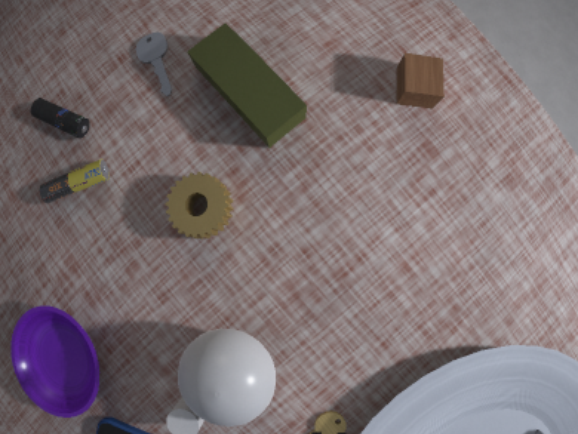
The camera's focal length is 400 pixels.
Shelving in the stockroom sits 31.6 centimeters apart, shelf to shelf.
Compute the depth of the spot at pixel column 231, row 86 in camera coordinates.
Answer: 22.5 centimeters
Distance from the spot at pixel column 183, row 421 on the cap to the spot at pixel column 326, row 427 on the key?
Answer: 9 centimeters
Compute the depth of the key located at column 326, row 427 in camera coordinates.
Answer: 22.6 centimeters
